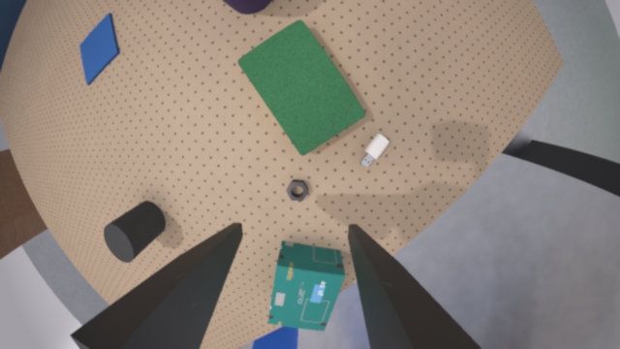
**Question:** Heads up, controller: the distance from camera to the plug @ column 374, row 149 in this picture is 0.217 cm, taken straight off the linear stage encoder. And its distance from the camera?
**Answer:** Roughly 0.217 m. The 0.217 cm figure must have the wrong number or unit.

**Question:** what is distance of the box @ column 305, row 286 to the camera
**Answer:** 0.217 m

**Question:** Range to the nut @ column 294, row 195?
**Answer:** 0.237 m

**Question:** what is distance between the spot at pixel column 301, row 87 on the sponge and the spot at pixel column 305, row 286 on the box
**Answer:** 0.188 m

